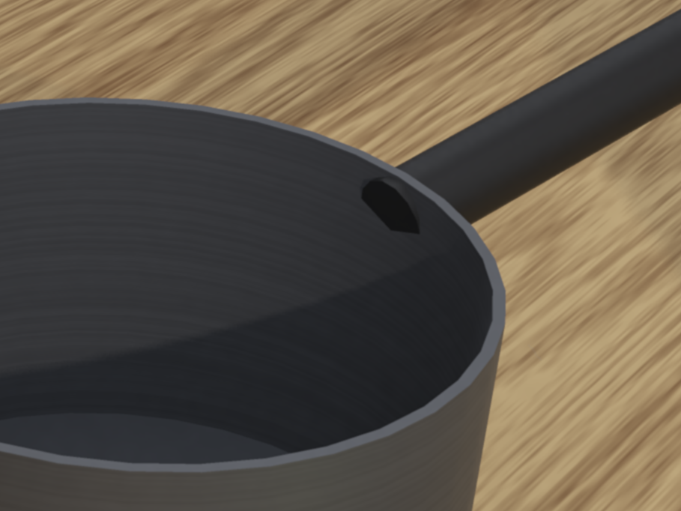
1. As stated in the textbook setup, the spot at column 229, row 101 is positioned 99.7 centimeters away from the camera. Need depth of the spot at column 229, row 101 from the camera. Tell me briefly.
Using the given value, 99.7 centimeters.
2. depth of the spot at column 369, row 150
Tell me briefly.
97.7 centimeters from the camera.
